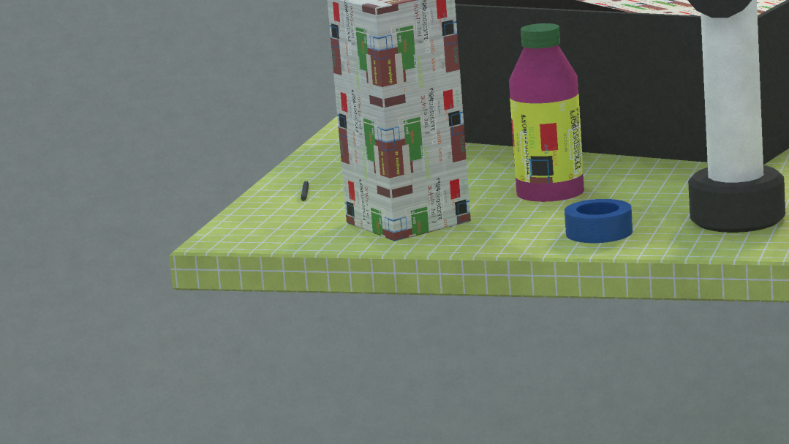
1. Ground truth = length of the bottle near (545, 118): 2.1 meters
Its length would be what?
2.1 meters can't be right. It looks like about 0.14 meters.
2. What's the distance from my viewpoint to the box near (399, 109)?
Around 1.82 meters
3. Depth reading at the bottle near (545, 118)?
Around 1.89 meters
